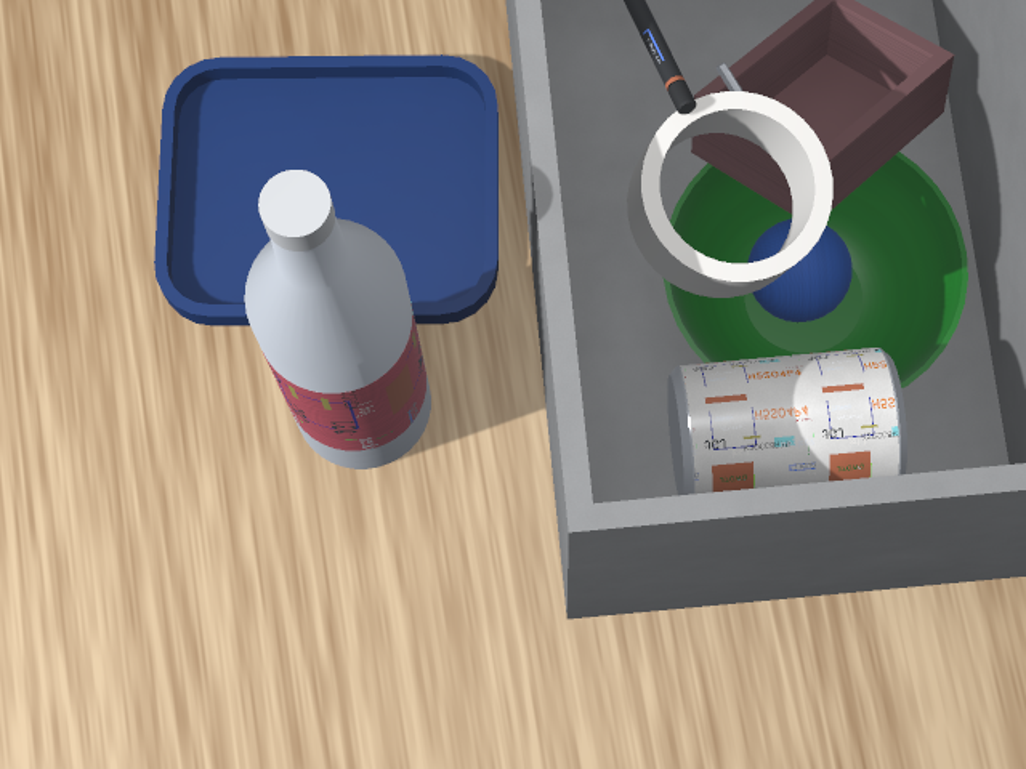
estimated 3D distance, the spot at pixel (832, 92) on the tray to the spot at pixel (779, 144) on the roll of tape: 4.8 inches
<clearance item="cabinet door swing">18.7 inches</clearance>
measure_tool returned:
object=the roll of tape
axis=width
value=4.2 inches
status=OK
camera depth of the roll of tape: 41.6 inches
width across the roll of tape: 4.2 inches
